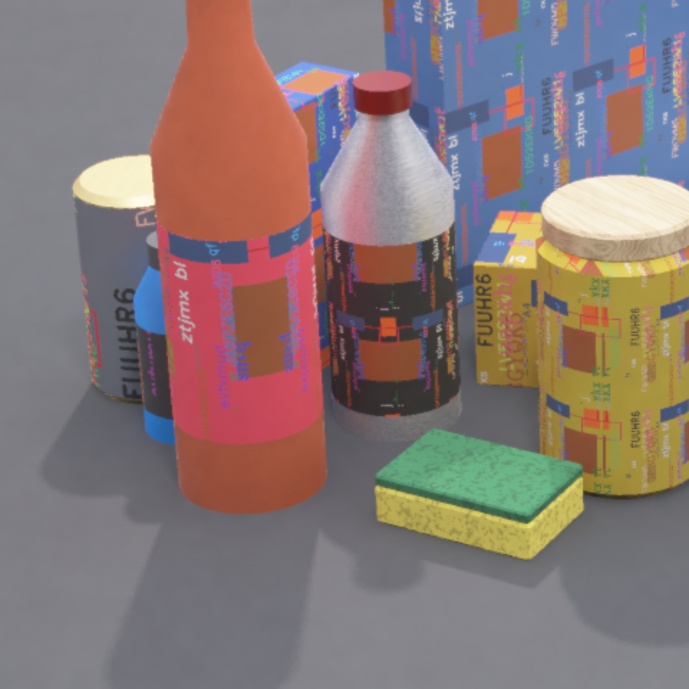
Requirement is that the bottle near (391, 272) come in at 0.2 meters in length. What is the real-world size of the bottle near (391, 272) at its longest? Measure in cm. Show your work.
Depth ≈ 140.6 cm
Edge pixels: (380, 70), (399, 440)
Size in pixels = √((399 − 380)² + (440 − 70)²) = 370 px
Focal length ≈ 2710 px
Actual size = depth × size in pixels ÷ focal length = 140.6 × 370 ÷ 2710 = 19.2 cm
